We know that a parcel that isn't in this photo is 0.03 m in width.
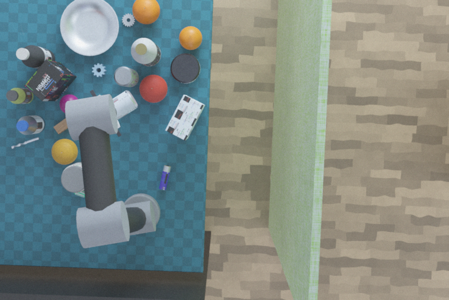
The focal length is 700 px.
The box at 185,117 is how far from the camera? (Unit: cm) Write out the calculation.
Actual size ≈ 6.2 cm
Edges: (174, 112), (195, 123)
Apparent size = √((195 - 174)² + (123 - 112)²) = 24 px
Distance = focal length · actual size / apparent size = 700 · 6.2 / 24 = 180.8 cm
